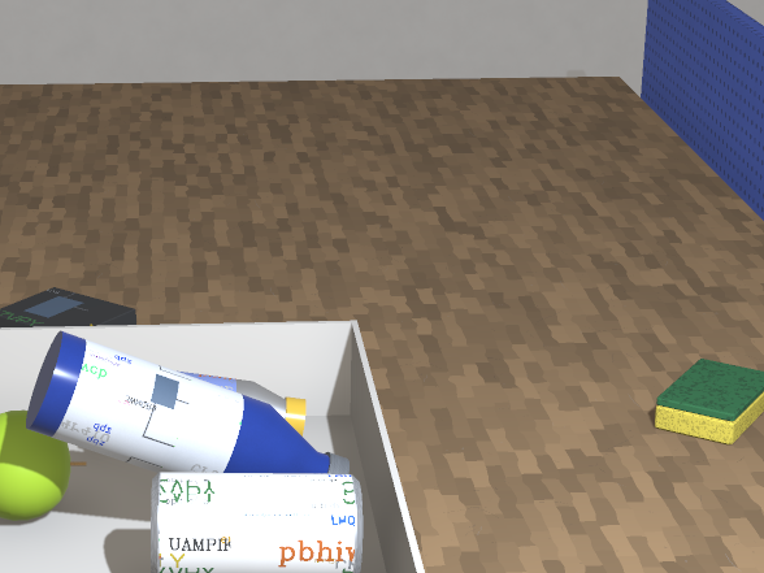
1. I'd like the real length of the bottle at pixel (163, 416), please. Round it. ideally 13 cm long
18 cm
